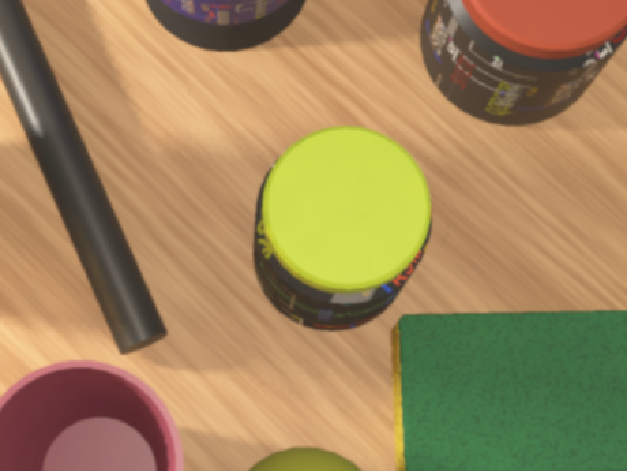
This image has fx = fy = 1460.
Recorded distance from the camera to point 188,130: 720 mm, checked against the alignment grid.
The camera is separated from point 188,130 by 720 mm.
